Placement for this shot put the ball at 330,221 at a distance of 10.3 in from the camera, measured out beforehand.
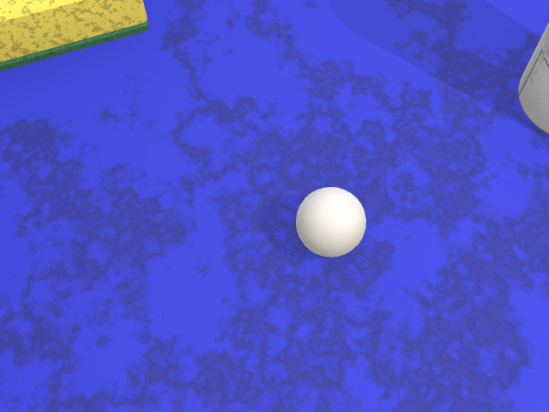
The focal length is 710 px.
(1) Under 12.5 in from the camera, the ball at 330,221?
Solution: Yep
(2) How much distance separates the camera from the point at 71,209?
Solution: 11.5 in
